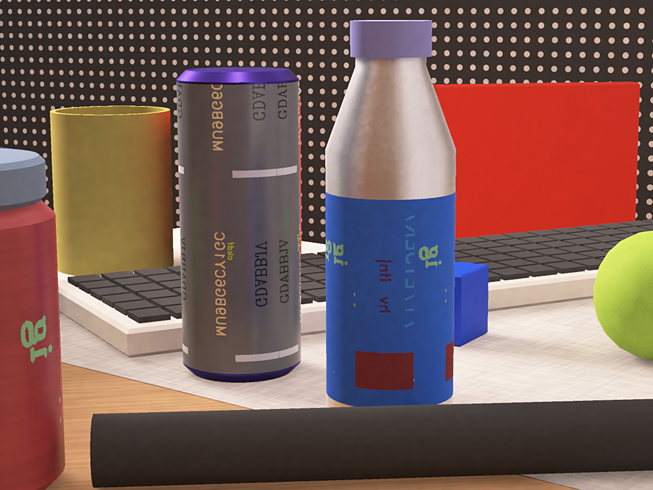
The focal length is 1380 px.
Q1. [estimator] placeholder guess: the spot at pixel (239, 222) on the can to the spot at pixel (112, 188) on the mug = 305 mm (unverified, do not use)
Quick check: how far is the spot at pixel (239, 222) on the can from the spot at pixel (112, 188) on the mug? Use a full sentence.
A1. Taking depth into account, the spot at pixel (239, 222) on the can and the spot at pixel (112, 188) on the mug are 255 mm apart.

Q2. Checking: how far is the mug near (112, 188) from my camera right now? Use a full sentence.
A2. The depth of the mug near (112, 188) is 819 mm.

